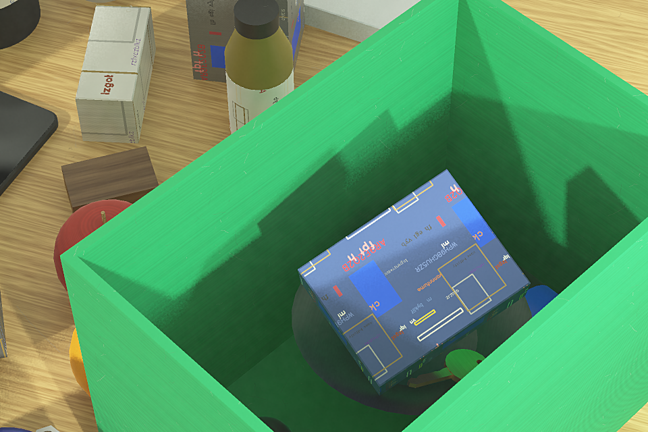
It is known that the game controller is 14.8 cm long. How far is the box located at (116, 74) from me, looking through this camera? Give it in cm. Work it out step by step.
Physical size ≈ 10.5 cm
Opposite edges: (103, 141), (128, 6)
Apparent size = √((128 − 103)² + (141 − 6)²) = 137 px
Focal length ≈ 1600 px
Depth = focal length × physical size / apparent size = 1600 × 10.5 / 137 = 122.6 cm
